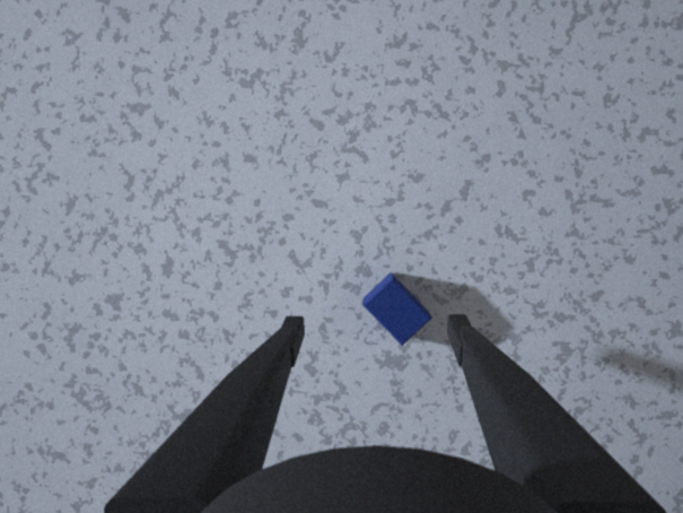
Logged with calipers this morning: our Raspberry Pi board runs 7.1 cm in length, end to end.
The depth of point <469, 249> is 24.5 cm.
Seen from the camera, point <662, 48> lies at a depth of 22.9 cm.
